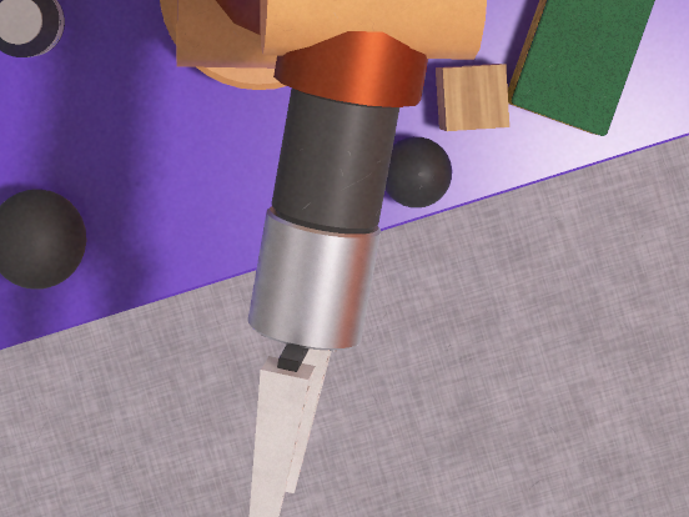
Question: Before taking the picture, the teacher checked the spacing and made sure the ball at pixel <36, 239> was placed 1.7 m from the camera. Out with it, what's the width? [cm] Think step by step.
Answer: Depth = 170.0 cm (from the question)
Edges: (1, 274), (71, 204)
Size in pixels = sqrt((71 - 1)^2 + (274 - 204)^2) = 99 px
Focal length: about 2370 px
True size = depth * size in pixels / focal length = 170.0 * 99 / 2370 = 7.1 cm
